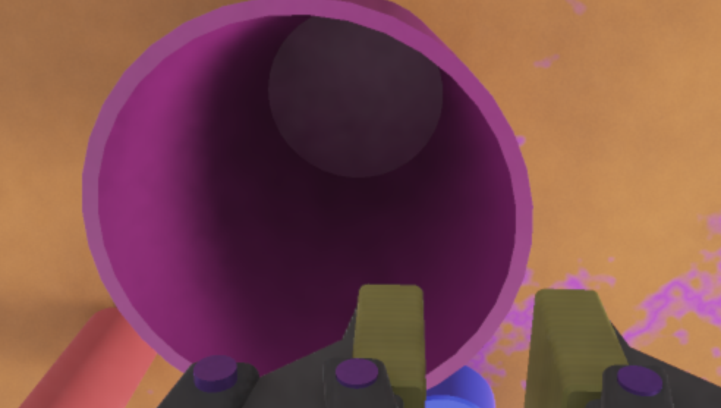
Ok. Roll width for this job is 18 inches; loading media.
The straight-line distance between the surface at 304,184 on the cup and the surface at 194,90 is 2.5 inches.
